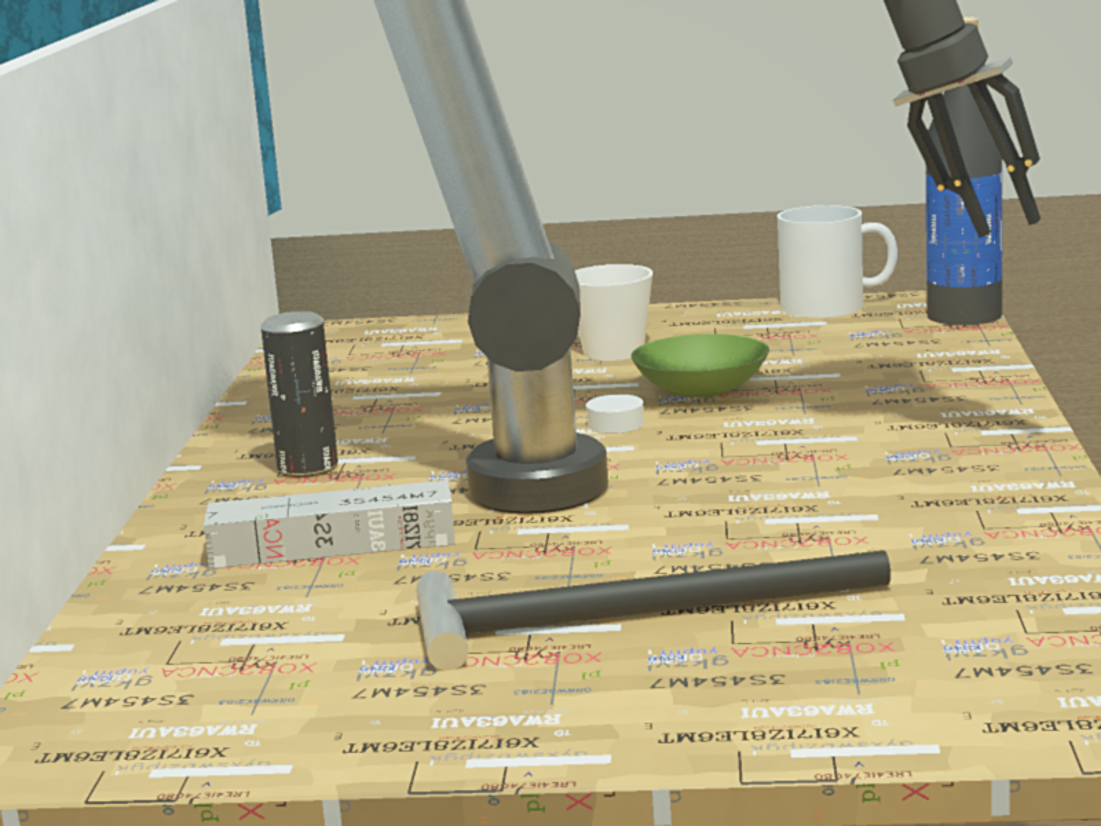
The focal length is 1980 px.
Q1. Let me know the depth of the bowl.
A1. Around 189 centimetres.

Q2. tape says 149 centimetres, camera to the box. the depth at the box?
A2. 149 centimetres.

